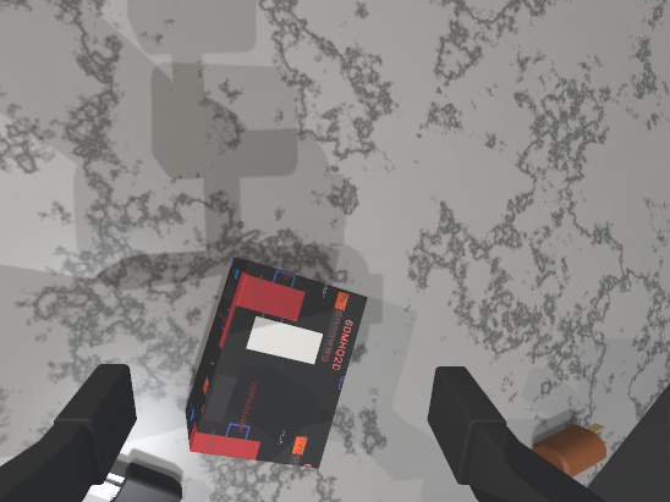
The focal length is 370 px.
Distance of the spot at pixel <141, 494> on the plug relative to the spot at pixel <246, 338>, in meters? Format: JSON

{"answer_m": 0.095}

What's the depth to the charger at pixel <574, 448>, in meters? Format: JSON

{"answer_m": 0.284}

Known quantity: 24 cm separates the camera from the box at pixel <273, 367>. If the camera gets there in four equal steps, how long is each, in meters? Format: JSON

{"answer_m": 0.06}

